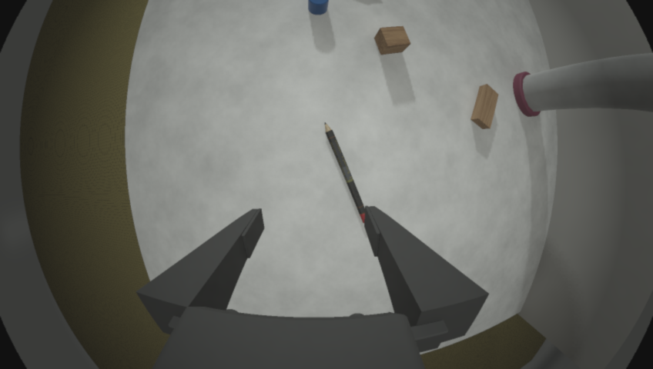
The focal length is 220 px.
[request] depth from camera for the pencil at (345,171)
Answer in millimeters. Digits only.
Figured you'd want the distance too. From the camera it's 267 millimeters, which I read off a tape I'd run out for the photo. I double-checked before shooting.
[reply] 267
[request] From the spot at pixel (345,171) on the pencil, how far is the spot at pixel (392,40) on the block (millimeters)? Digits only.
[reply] 180
